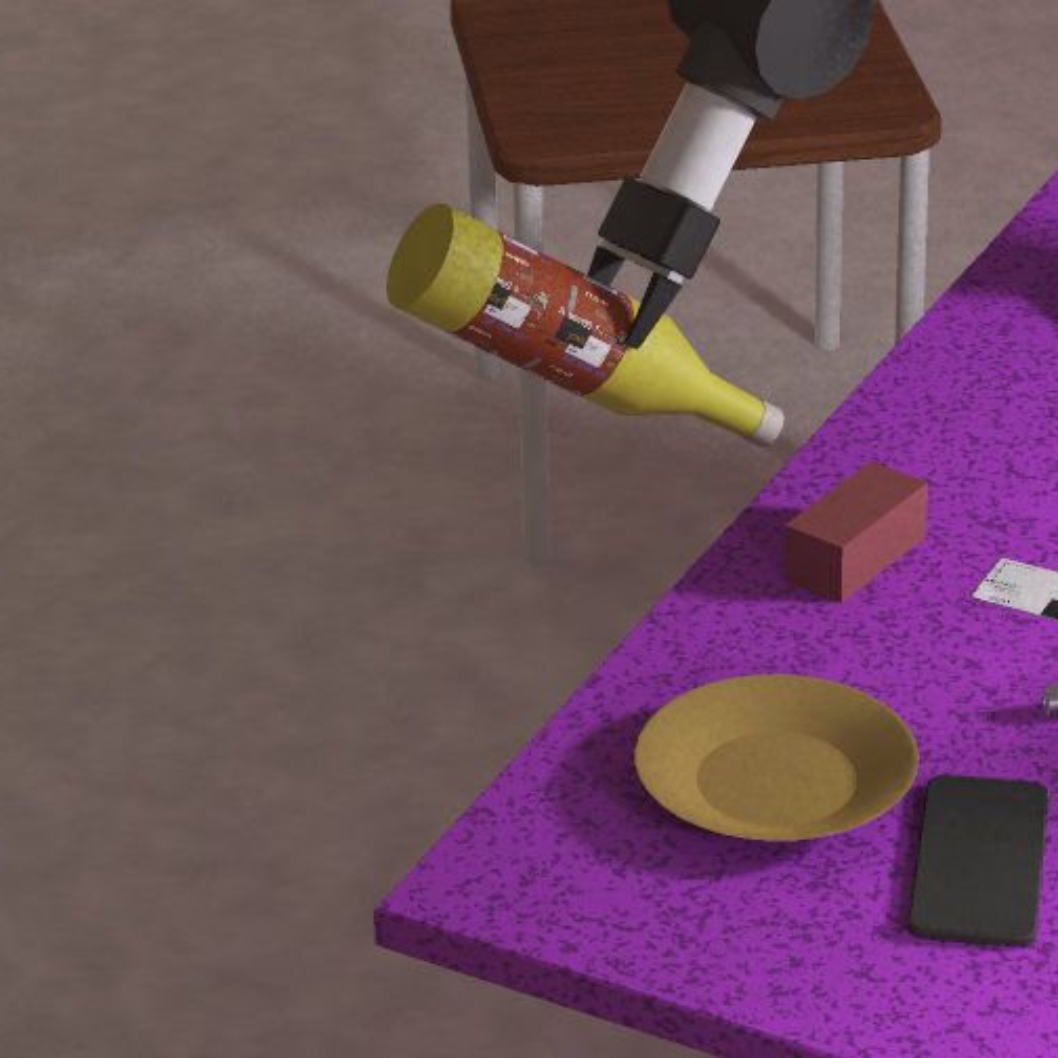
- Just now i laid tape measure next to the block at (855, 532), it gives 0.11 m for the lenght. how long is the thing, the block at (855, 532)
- 0.11 m
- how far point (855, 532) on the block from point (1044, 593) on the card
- 0.13 m
